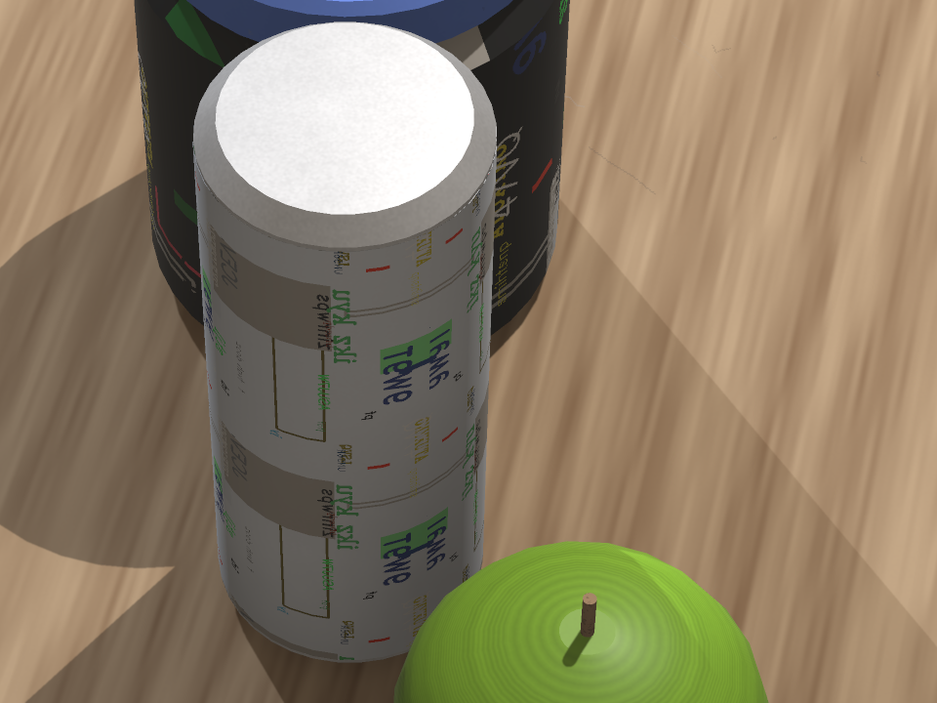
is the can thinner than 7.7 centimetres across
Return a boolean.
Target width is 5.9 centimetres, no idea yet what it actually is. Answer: True
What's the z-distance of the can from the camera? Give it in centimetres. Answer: The camera is 64.9 centimetres from the can.
